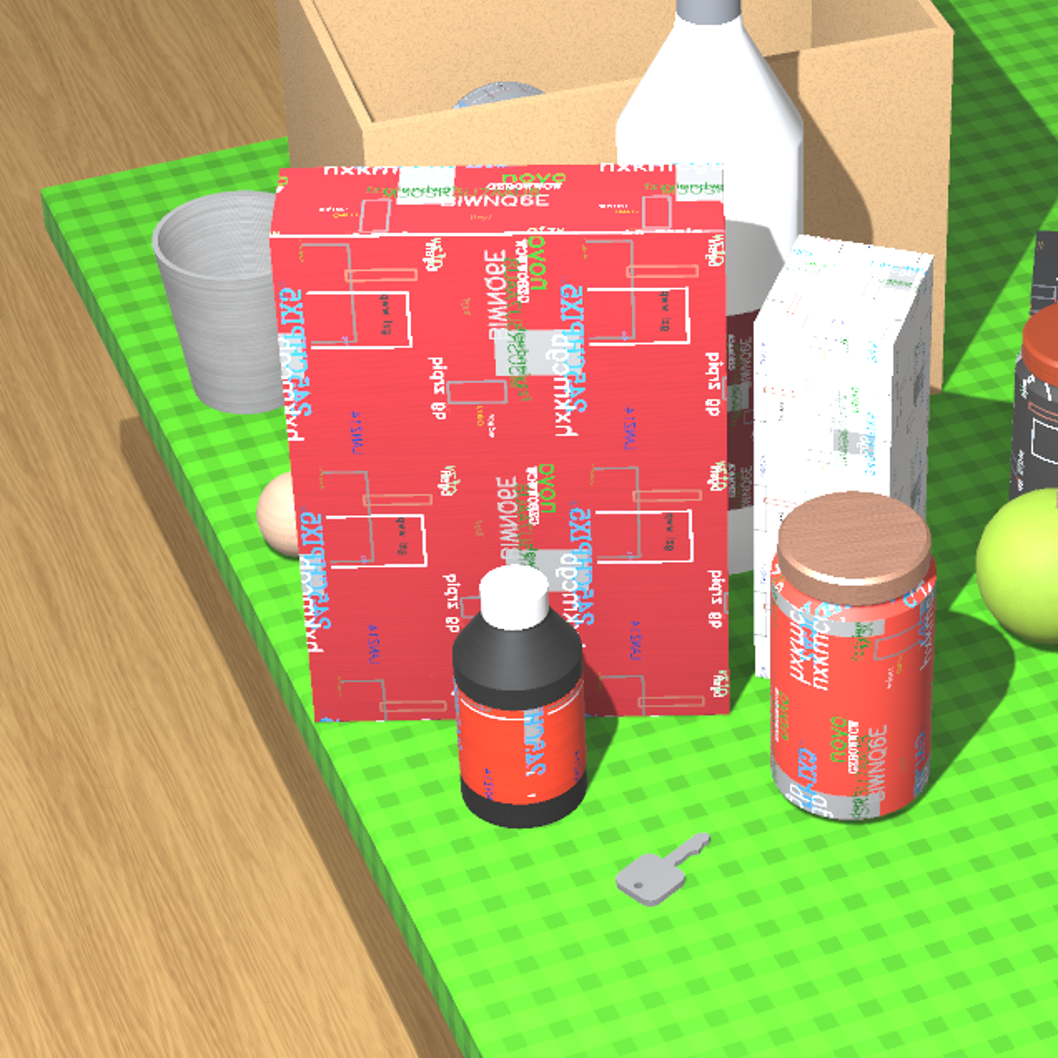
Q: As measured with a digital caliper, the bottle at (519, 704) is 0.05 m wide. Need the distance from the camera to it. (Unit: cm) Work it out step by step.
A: True size ~ 5.0 cm, as given
Edge pixels: (454, 699), (583, 694)
Size in the image = sqrt((583 - 454)**2 + (699 - 694)**2) = 129 px
Focal length ~ 3670 px
Depth = focal length * true size / size in the image = 3670 * 5.0 / 129 = 142.2 cm
